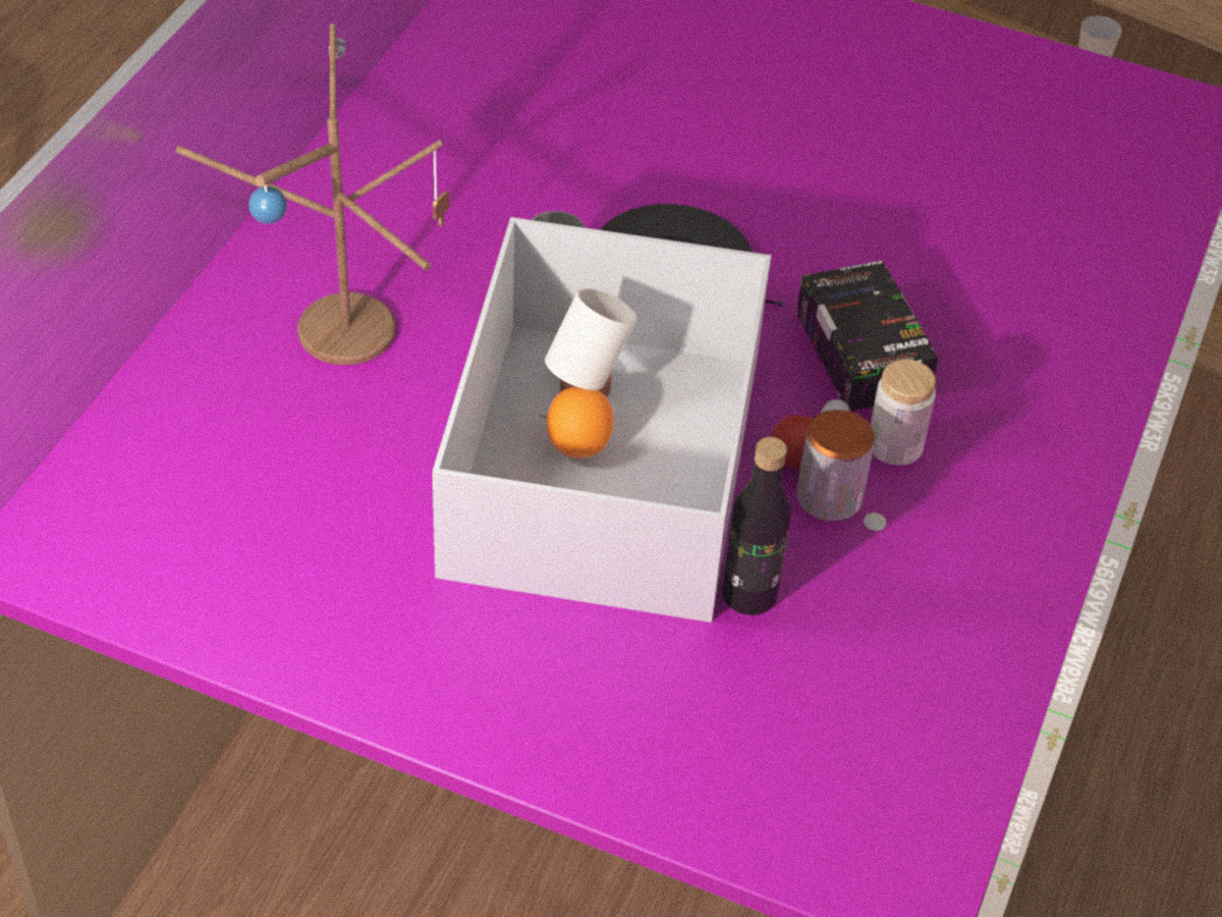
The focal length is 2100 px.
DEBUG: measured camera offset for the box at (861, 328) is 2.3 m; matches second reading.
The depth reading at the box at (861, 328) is 2.3 m.
